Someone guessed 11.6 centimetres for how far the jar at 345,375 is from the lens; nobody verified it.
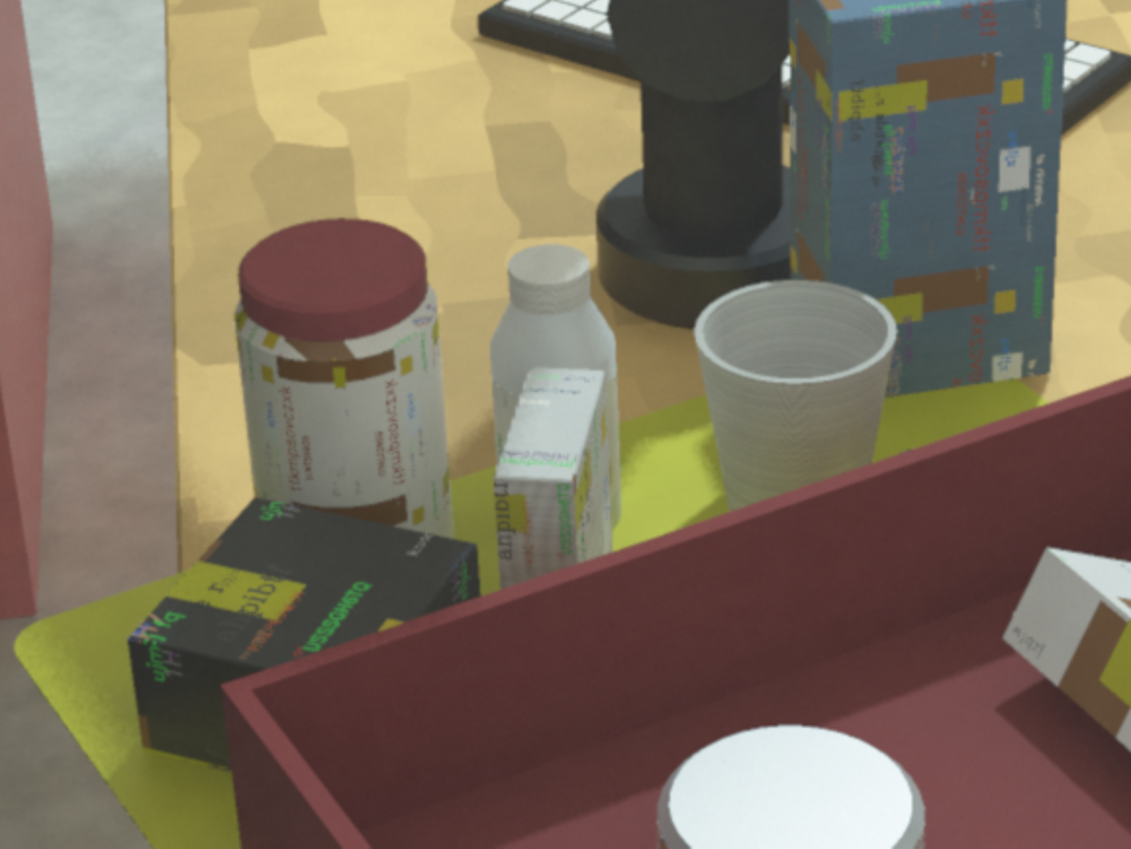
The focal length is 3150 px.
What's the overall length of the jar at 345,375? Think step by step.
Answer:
Depth ≈ 115.1 cm
Endpoints: (329, 220), (350, 516)
Apparent size = √((350 − 329)² + (516 − 220)²) = 297 px
True size = depth × apparent size ÷ focal length = 115.1 × 297 ÷ 3150 = 10.9 cm
